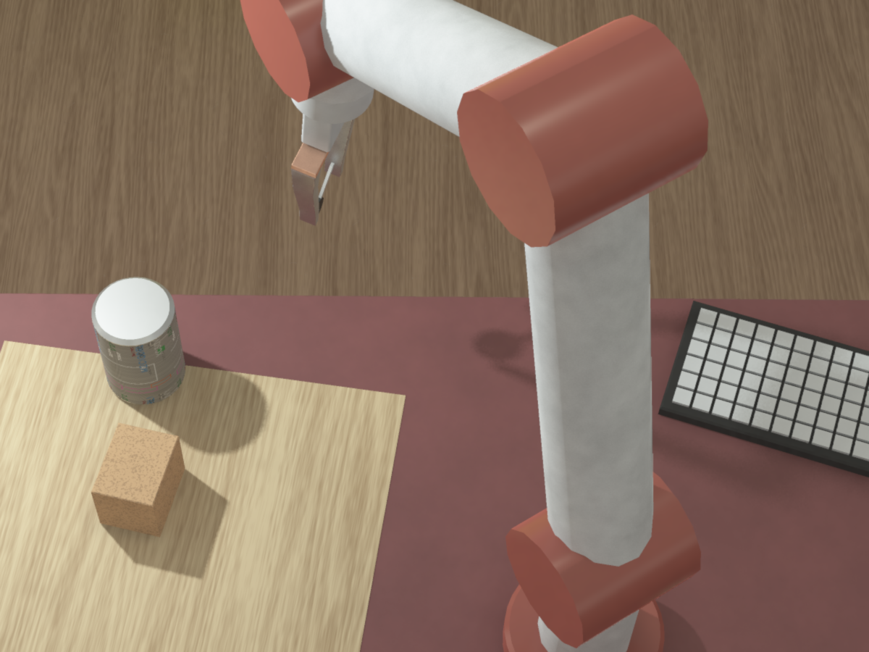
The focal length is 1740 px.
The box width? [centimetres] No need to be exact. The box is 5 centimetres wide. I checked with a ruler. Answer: 5 centimetres
